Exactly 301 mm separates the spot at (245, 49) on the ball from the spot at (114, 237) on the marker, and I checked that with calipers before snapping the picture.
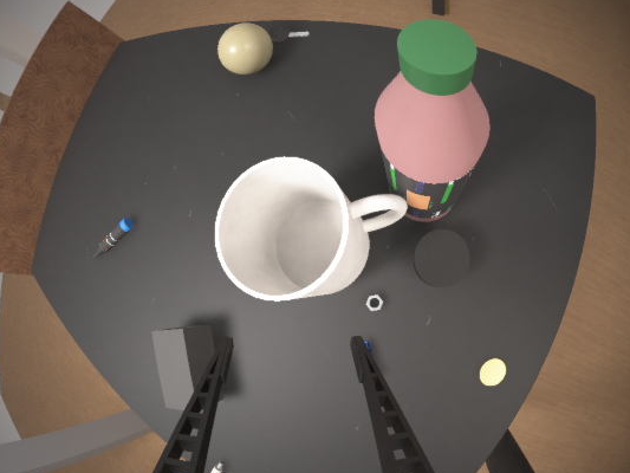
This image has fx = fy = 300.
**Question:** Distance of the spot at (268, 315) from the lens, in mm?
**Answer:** 280 mm.

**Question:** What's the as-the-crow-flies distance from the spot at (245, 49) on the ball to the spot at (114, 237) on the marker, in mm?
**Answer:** 301 mm.

